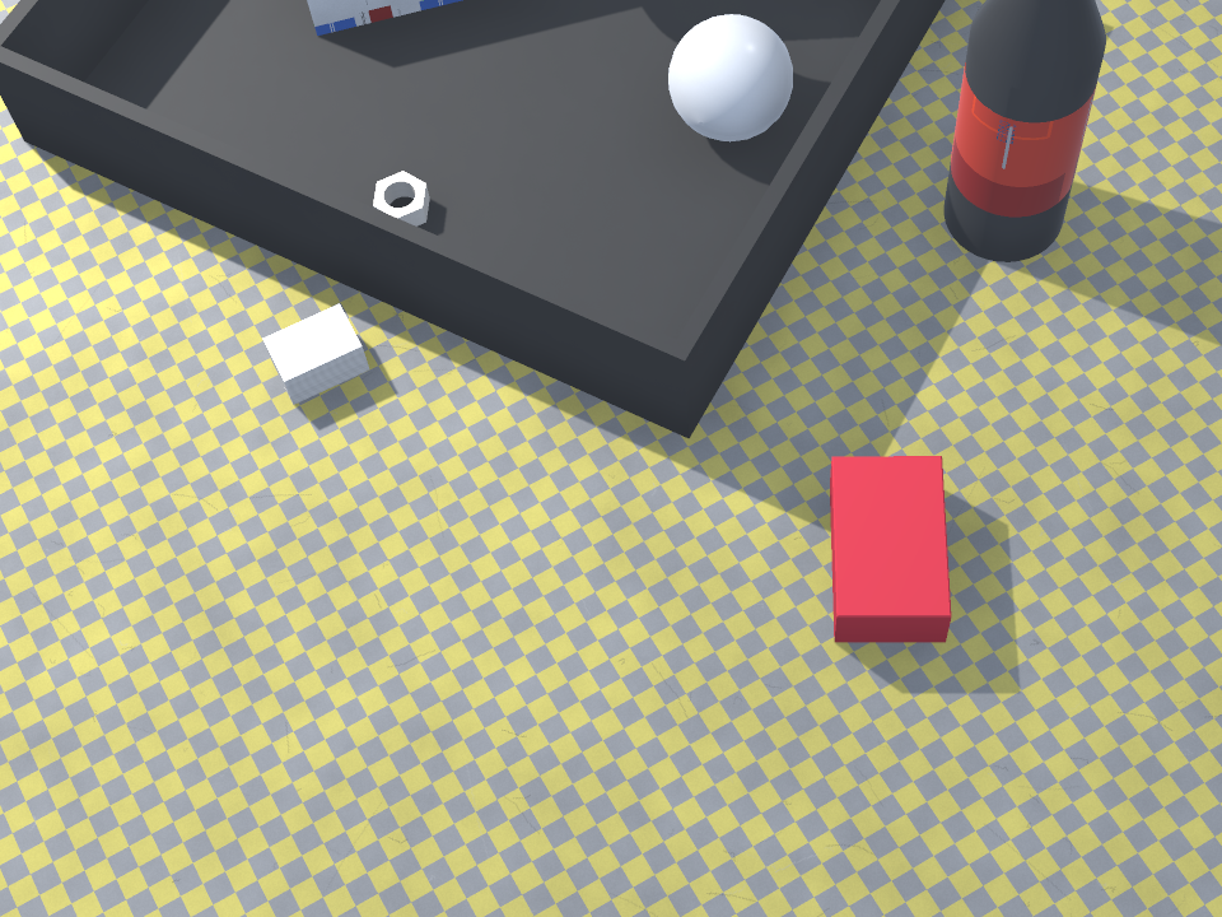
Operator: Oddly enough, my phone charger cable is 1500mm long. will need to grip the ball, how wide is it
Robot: 62mm.
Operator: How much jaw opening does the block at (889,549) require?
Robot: 51mm.
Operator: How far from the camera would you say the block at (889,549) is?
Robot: 917mm.
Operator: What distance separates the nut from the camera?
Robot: 1050mm.
